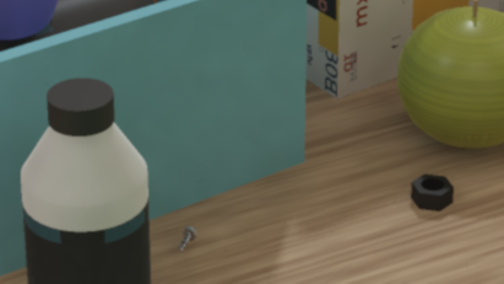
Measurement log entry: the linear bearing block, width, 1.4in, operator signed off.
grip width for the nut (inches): 0.9
